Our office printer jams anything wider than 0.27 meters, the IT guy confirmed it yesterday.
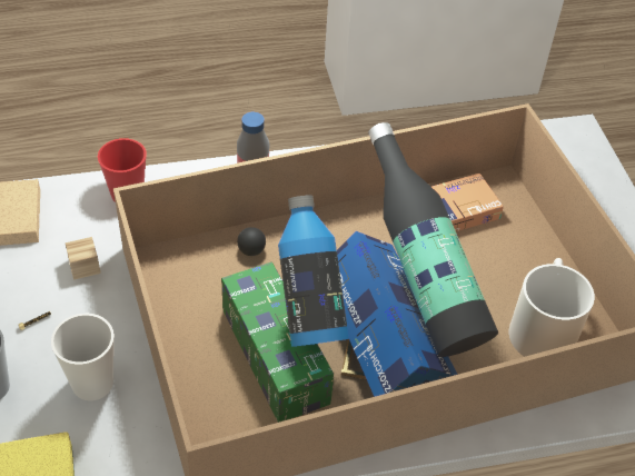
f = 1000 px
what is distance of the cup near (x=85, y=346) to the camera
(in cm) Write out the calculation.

True size ≈ 10.5 cm
Opposite edges: (82, 314), (82, 398)
Size in the image = 398 - 314 = 84 px
Distance from the camera = focal length × true size / size in the image = 1000 × 10.5 / 84 = 125.0 cm
